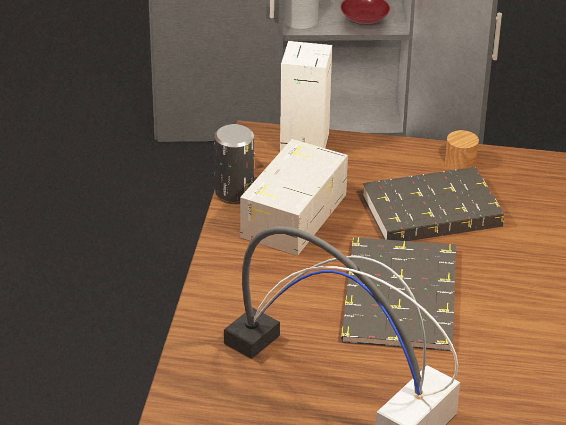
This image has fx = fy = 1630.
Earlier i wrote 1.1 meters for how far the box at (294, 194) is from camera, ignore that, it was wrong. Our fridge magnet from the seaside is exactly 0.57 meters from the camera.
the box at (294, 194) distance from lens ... 2.65 meters.
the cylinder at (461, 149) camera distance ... 2.83 meters.
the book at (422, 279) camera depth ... 2.6 meters.
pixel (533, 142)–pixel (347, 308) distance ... 1.82 meters.
